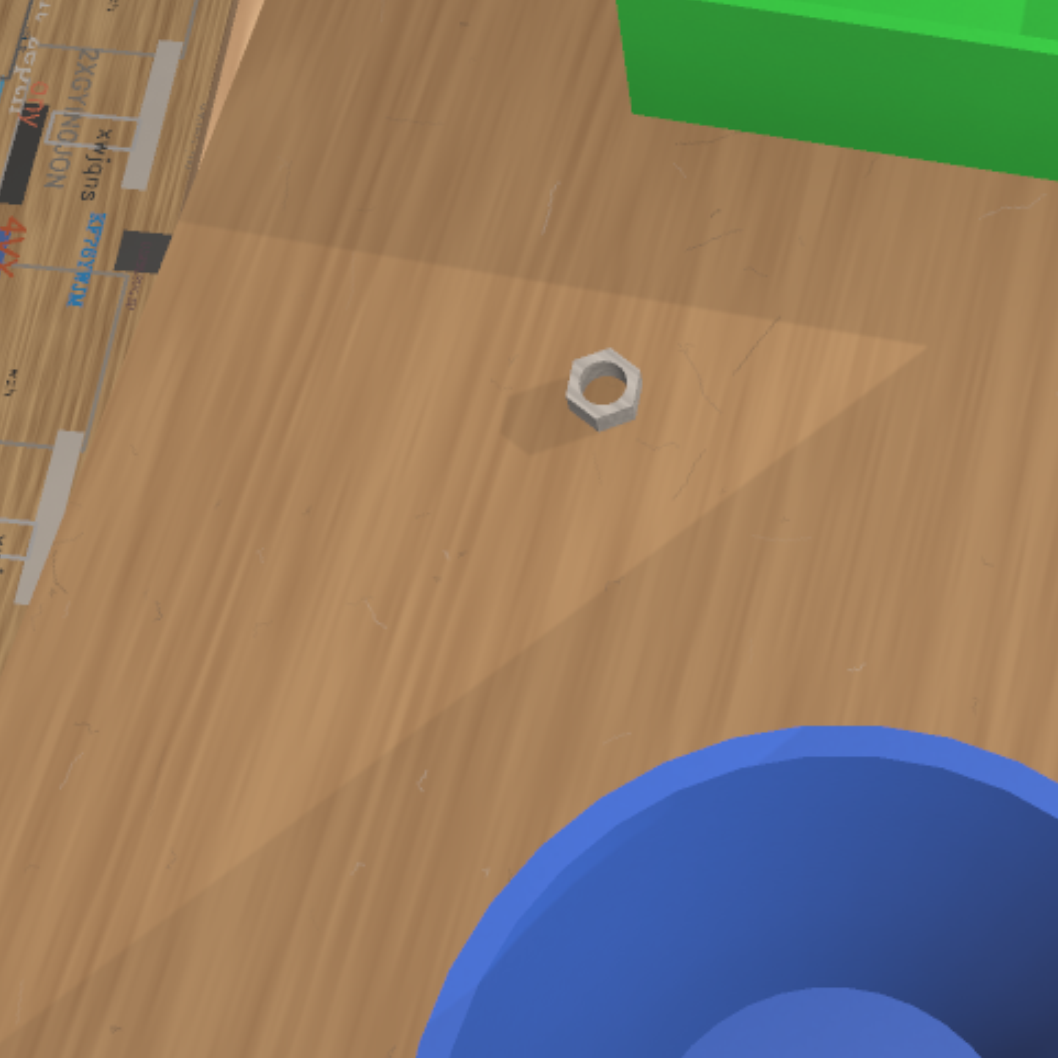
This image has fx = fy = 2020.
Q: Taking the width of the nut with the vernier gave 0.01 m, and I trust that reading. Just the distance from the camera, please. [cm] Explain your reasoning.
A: Actual size = 1.0 cm (as stated)
Edges: (569, 401), (640, 377)
Size in pixels = sqrt((640 - 569)^2 + (401 - 377)^2) = 75 px
Distance = focal length * actual size / size in pixels = 2020 * 1.0 / 75 = 26.9 cm
